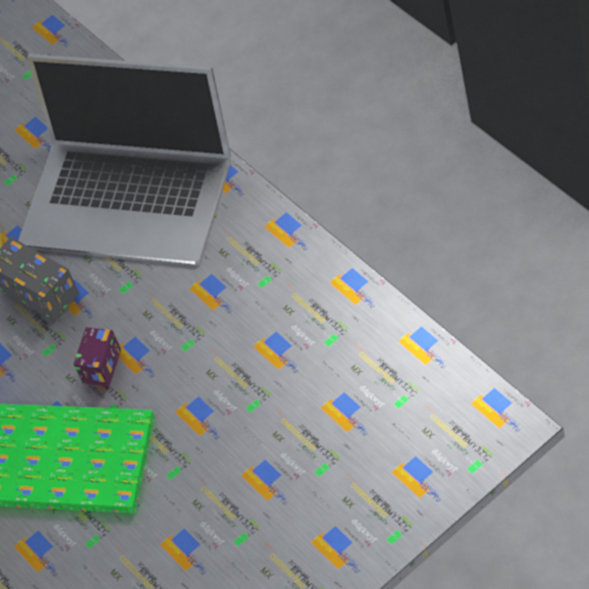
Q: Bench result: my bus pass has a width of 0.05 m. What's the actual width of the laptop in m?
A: 0.33
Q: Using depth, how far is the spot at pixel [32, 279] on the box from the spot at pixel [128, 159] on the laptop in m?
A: 0.31
